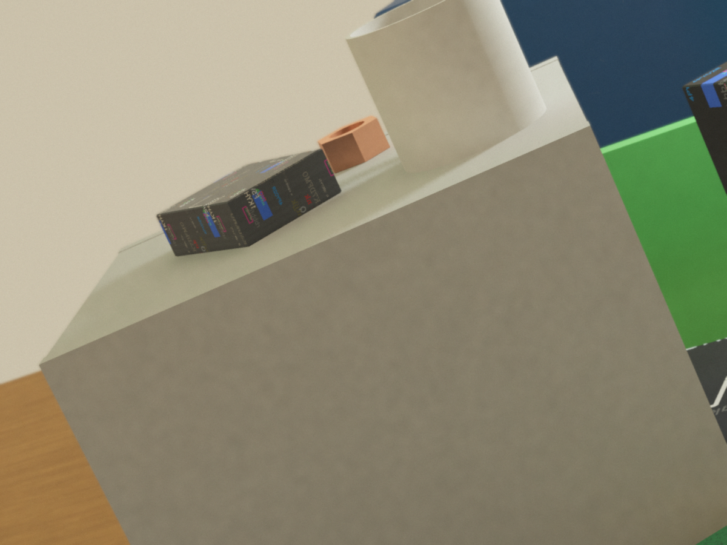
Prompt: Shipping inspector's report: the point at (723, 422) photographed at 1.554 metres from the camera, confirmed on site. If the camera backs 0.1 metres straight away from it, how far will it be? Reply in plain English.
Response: That would be 1.654 metres.

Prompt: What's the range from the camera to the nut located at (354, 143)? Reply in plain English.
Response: The camera is separated from the nut located at (354, 143) by 1.522 metres.

